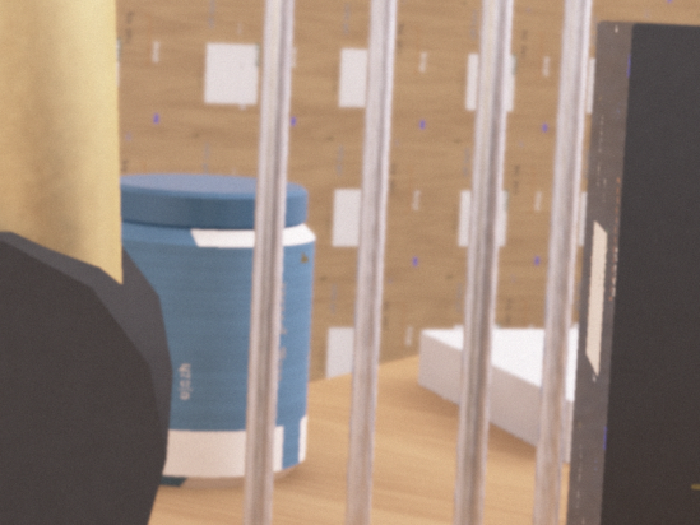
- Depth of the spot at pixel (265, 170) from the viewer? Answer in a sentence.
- The spot at pixel (265, 170) sits 57.8 cm from the camera.
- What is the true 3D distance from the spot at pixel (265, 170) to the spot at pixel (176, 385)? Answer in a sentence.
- Measured point to point, the spot at pixel (265, 170) and the spot at pixel (176, 385) are 20.8 cm apart.
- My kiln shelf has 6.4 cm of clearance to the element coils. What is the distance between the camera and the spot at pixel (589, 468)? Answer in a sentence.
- Relative to the camera, the spot at pixel (589, 468) sits at a depth of 39.4 cm.
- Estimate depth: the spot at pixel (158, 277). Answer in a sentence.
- The distance from the camera to the spot at pixel (158, 277) is 76.4 cm.
